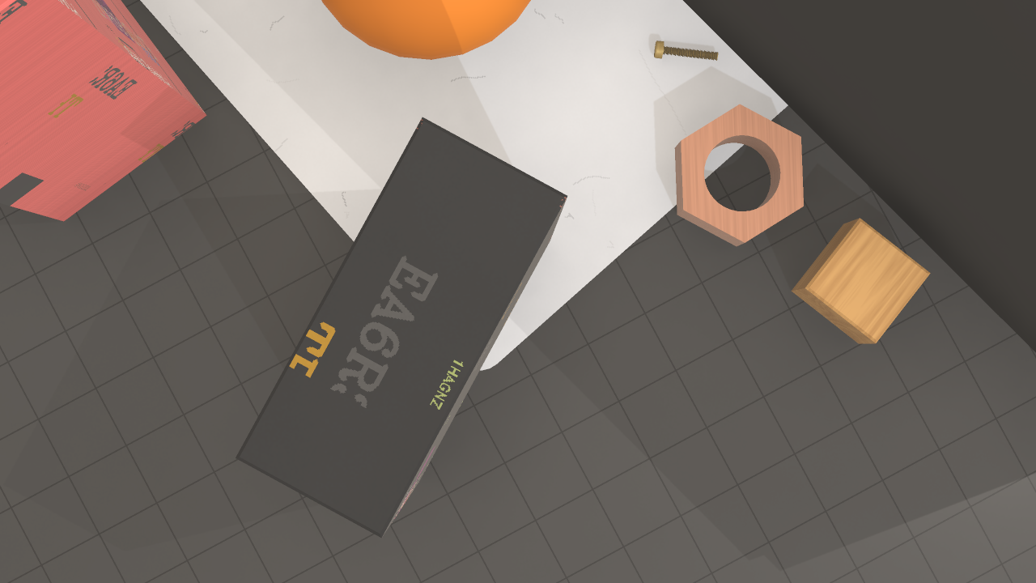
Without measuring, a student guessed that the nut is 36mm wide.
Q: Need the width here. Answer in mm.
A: Somewhere near 46mm.
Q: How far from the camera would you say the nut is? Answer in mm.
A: It's roughly 549mm from the lens.
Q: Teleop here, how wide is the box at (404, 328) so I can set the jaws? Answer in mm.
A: It's about 39mm across.
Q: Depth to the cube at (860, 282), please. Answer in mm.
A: That's 541mm.
